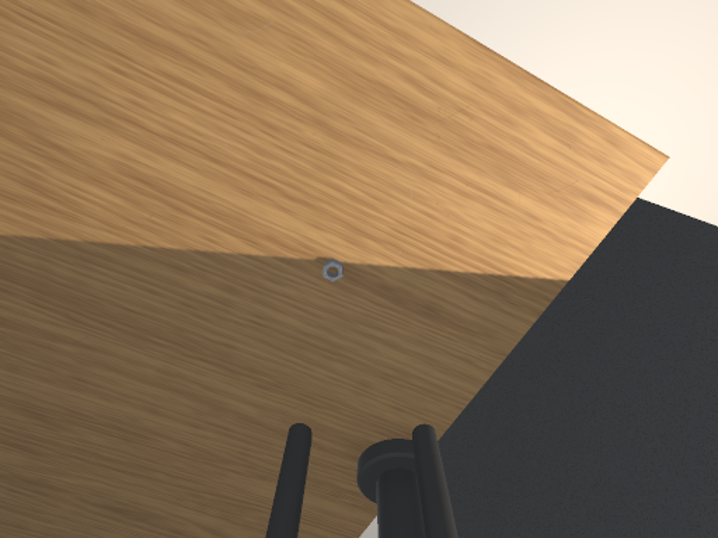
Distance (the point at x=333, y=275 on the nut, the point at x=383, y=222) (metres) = 0.06
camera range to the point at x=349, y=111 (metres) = 0.26
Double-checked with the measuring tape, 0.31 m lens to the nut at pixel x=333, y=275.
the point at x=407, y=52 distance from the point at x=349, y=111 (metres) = 0.05
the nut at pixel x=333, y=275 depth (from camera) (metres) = 0.31
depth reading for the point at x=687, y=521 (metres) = 0.43
